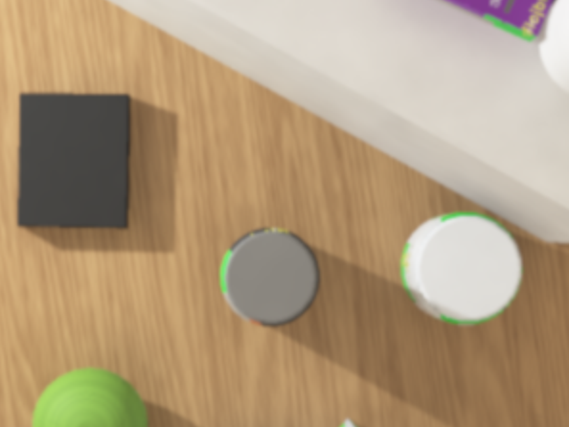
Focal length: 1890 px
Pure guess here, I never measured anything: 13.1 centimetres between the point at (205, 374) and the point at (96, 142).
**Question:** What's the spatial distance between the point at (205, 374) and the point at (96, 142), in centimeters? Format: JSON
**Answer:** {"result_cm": 18.2}

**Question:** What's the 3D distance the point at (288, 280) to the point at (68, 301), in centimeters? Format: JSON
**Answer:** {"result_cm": 21.3}

